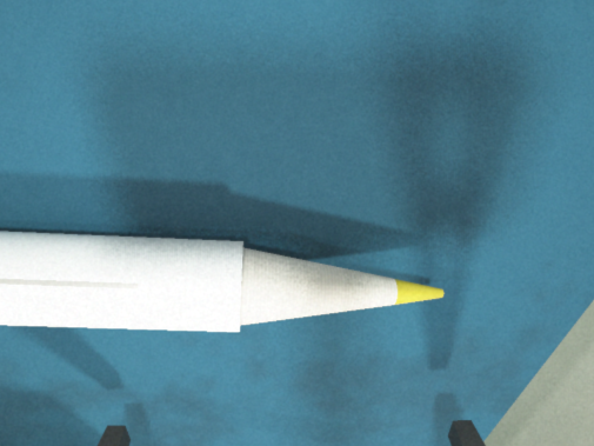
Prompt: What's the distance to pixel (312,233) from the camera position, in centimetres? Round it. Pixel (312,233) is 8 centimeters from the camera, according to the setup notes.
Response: 8 centimeters

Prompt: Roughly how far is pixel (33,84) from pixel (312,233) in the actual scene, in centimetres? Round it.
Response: 5 centimeters

